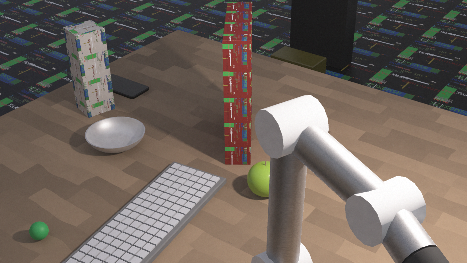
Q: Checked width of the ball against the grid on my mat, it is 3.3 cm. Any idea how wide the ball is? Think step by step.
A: Actual span = 3.3 cm (as stated)
Answer: 3.3 cm
